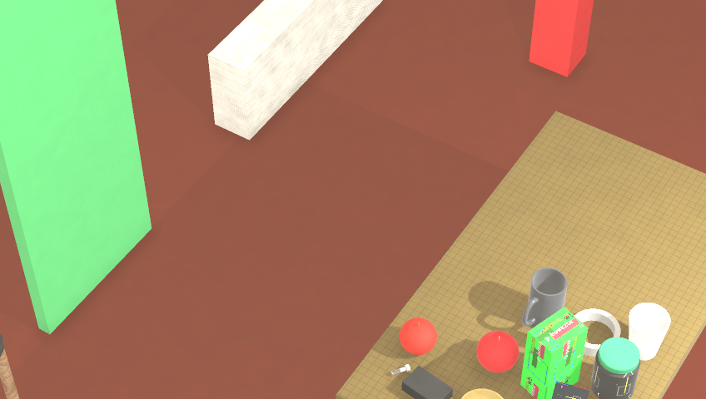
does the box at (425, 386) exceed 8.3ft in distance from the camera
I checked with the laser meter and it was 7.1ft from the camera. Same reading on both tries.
No
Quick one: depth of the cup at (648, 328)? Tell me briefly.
7.3ft.
